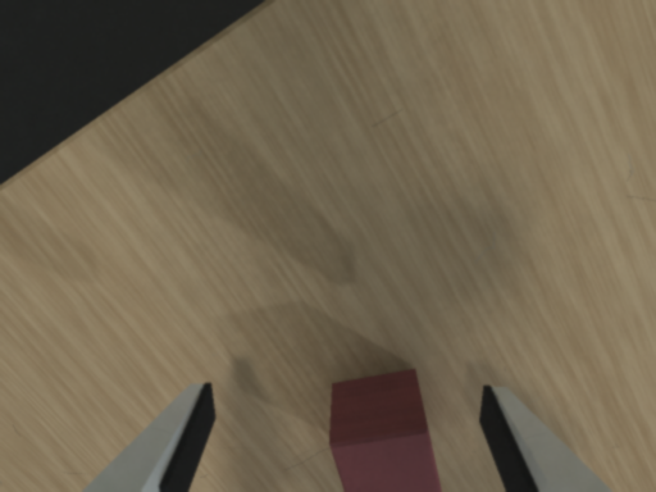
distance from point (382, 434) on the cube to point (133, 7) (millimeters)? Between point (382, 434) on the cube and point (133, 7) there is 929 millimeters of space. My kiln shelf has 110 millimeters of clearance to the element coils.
929 millimeters
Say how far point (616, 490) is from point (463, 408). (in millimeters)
It comes to 84 millimeters.
